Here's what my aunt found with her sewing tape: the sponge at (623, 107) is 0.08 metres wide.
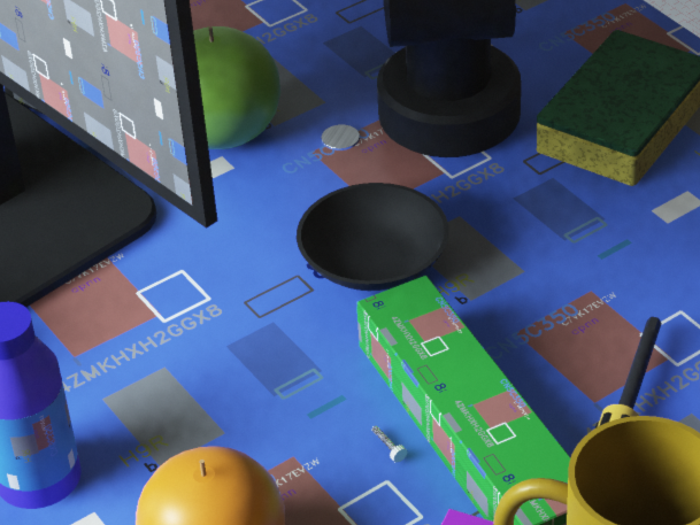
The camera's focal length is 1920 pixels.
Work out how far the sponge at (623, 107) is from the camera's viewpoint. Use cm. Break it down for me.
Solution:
Physical span = 8.0 cm (given)
Edges: (579, 69), (670, 143)
Span in the image = √((670 - 579)² + (143 - 69)²) = 117 px
Depth = focal length × physical span / span in the image = 1920 × 8.0 / 117 = 131.3 cm
